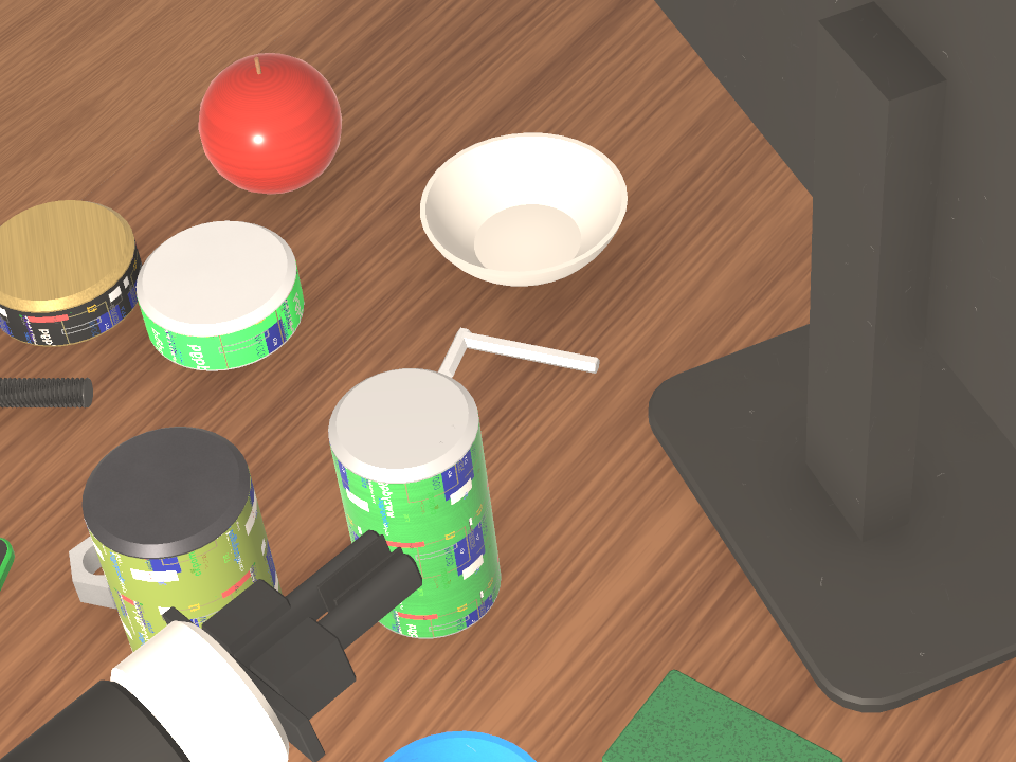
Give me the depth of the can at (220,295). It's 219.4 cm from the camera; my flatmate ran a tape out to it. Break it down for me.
Depth = 219.4 cm (from the question)
So the depth is 219.4 cm.
